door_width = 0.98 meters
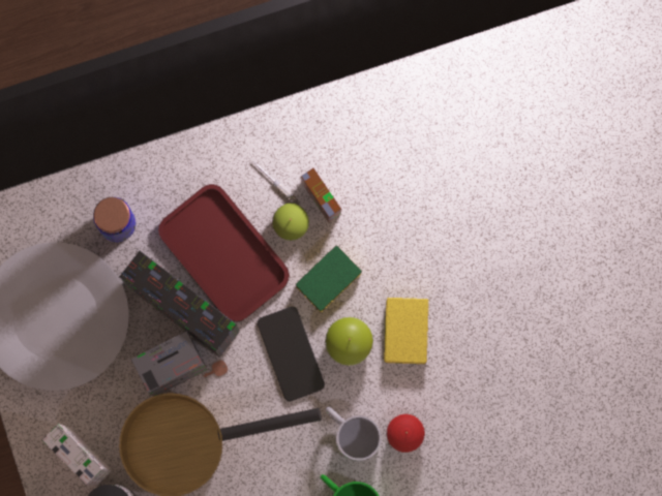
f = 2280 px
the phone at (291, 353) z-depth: 3.86 meters
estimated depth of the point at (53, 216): 3.88 meters
